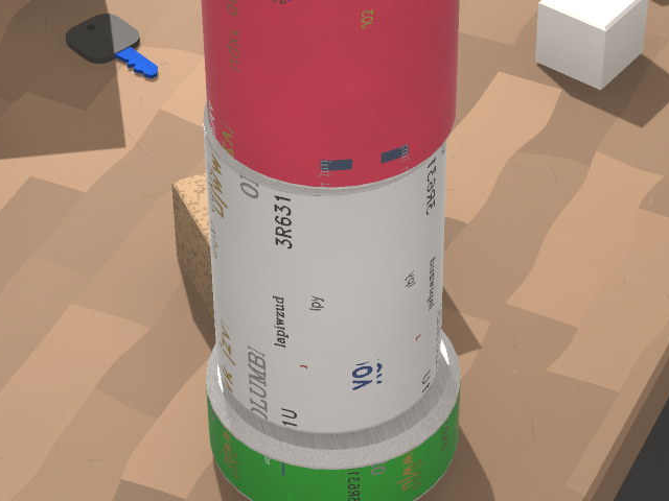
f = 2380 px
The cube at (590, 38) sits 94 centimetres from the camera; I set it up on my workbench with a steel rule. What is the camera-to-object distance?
Relative to the camera, the cube at (590, 38) sits at a depth of 94 centimetres.
